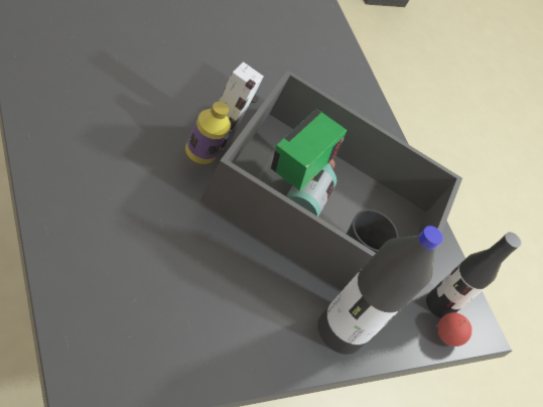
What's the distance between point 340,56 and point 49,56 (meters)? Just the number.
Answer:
0.67
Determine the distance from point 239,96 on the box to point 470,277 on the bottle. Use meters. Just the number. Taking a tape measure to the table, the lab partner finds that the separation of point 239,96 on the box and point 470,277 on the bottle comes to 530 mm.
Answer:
0.53
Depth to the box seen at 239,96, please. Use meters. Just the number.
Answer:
1.396
